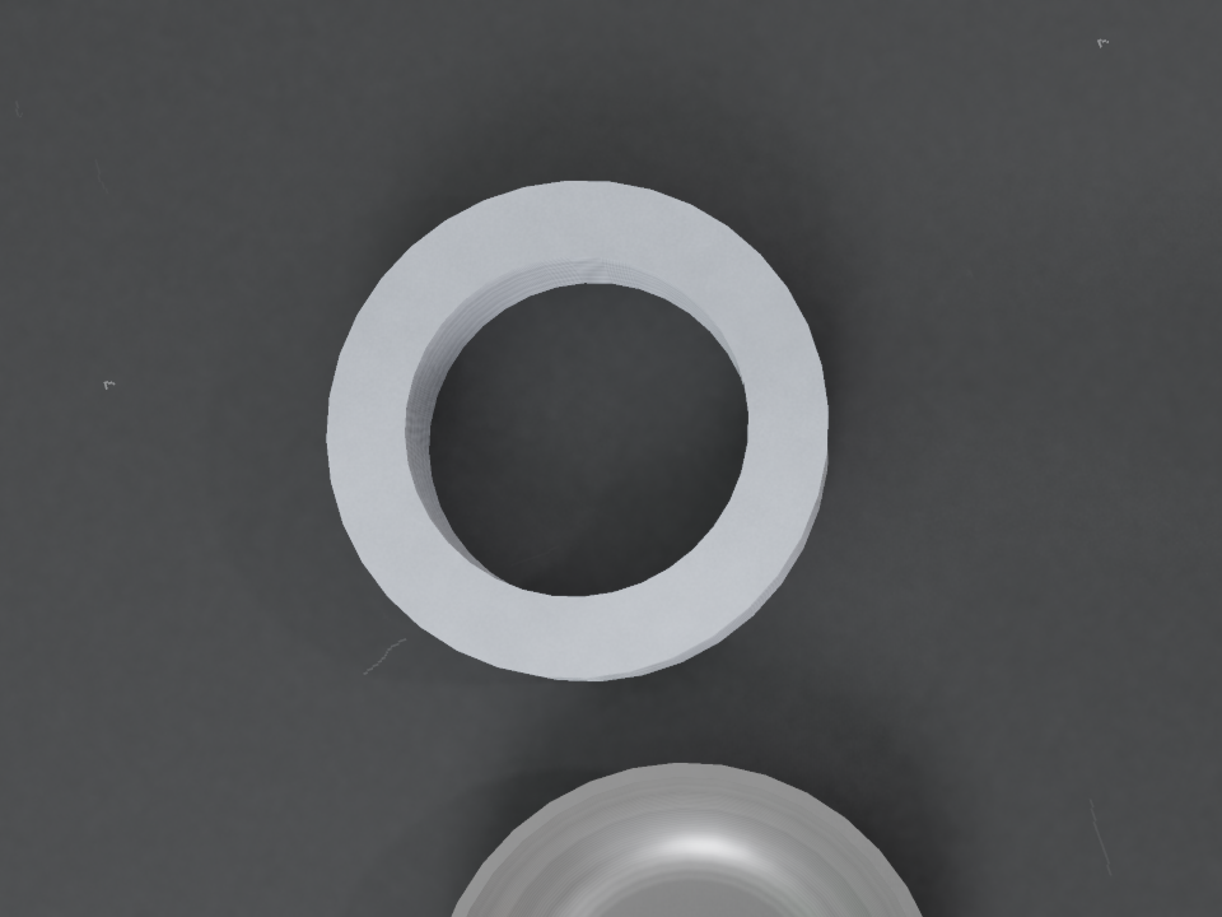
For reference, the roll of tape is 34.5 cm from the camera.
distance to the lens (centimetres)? 34.5 centimeters.
